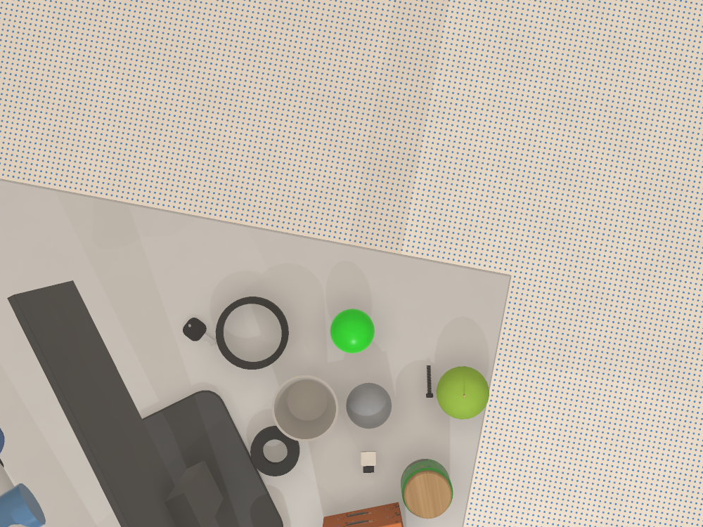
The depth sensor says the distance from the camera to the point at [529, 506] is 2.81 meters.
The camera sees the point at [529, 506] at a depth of 2.81 meters.
